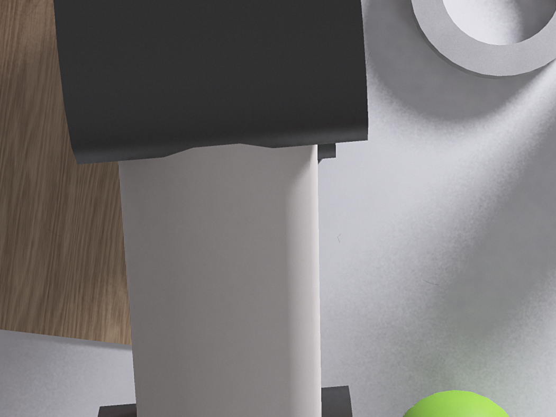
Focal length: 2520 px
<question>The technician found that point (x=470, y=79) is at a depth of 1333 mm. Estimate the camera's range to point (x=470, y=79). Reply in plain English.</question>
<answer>The distance from the camera to point (x=470, y=79) is 1333 mm.</answer>
